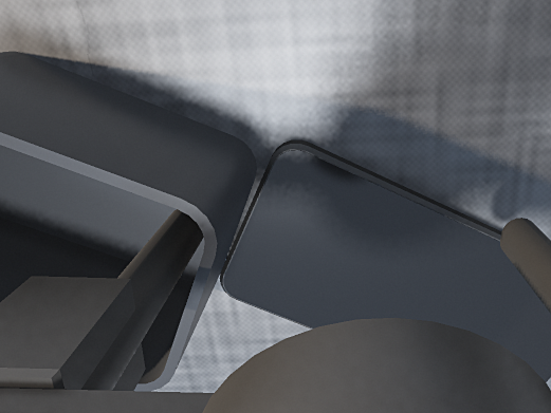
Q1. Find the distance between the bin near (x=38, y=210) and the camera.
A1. 19.2 cm

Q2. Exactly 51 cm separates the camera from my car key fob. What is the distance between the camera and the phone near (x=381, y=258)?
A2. 17.3 cm

